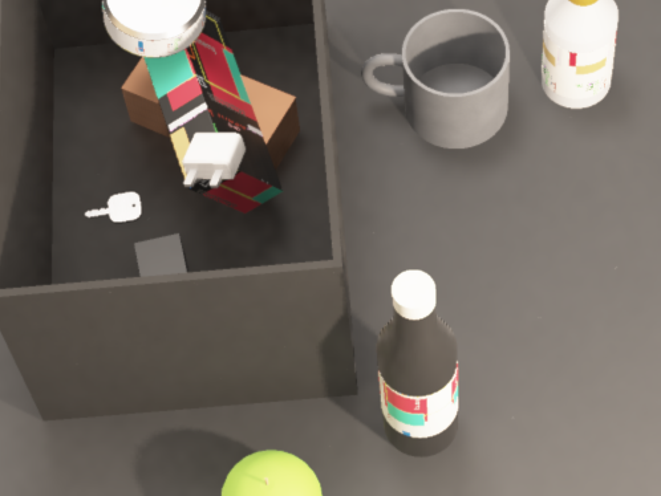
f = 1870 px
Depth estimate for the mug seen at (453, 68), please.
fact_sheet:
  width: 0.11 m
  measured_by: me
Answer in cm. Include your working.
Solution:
Physical size ≈ 11.0 cm, as given
Edges: (407, 115), (506, 41)
Size in pixels = √((506 − 407)² + (115 − 41)²) = 124 px
Distance = focal length × physical size ÷ size in pixels = 1870 × 11.0 ÷ 124 = 165.9 cm
